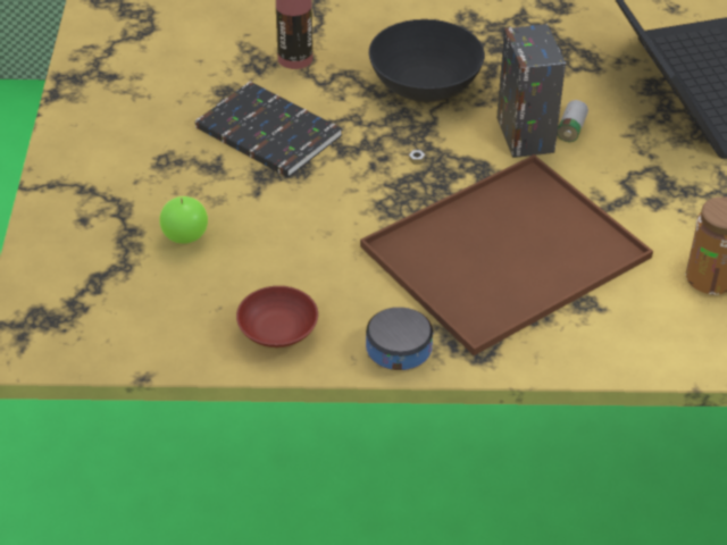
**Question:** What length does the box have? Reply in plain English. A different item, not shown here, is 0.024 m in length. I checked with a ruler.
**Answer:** I'd say 0.19 m.

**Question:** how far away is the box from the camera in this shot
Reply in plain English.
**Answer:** I'd say 2.13 m.

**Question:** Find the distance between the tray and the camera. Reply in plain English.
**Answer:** Around 2.06 m.

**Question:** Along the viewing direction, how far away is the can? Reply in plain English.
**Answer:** Its depth is about 1.9 m.

